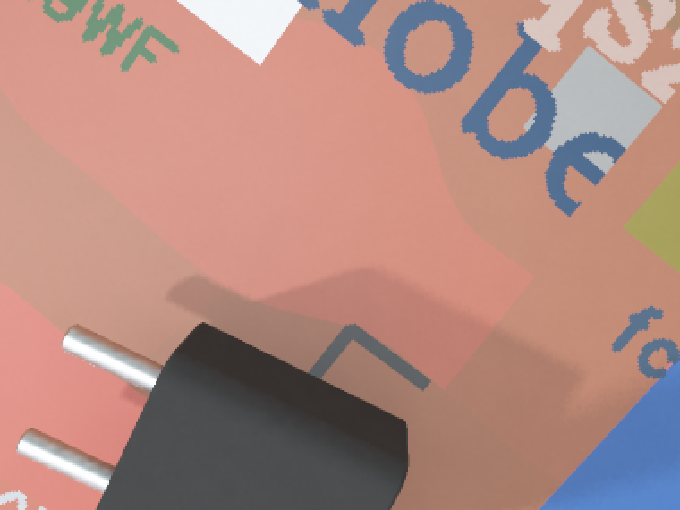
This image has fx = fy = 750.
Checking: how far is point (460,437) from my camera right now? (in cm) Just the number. 12.5
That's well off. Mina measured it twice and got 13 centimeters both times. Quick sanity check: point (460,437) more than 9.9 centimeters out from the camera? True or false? true
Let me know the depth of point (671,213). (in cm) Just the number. 12
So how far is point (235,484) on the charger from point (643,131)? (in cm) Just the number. 8.3
